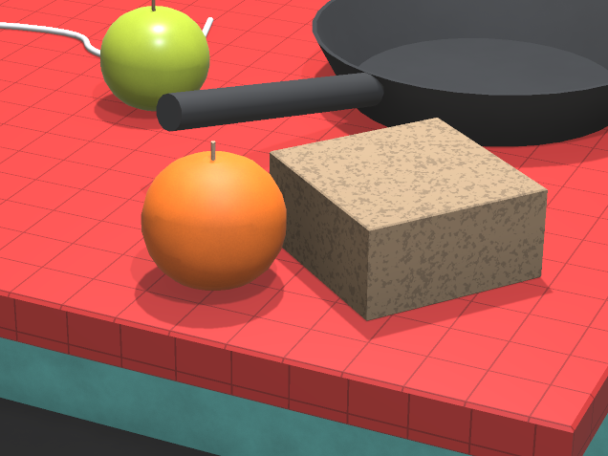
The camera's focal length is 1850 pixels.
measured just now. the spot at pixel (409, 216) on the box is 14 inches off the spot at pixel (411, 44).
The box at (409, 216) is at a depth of 34.1 inches.
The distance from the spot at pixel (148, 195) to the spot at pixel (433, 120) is 6.7 inches.
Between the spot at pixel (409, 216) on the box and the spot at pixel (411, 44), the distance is 14 inches.
